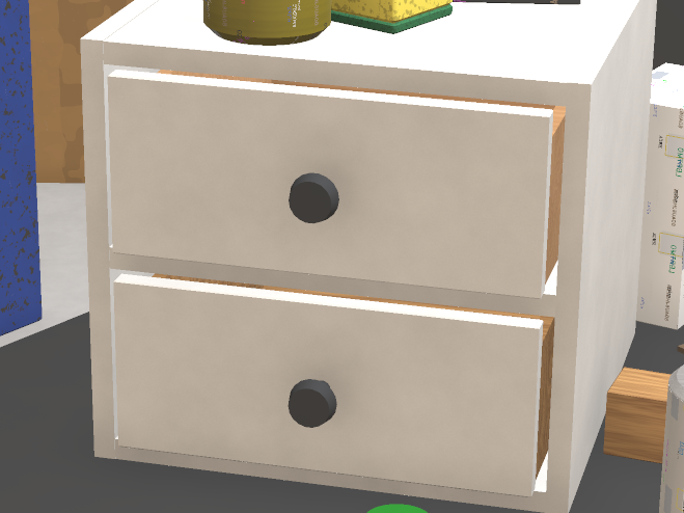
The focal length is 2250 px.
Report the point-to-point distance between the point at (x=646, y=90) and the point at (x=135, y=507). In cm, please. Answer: around 43 centimetres
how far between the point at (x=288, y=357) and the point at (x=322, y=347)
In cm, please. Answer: around 2 centimetres
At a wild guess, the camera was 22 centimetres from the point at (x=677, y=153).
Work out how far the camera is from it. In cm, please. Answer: around 151 centimetres
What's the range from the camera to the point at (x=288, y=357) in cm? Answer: around 129 centimetres
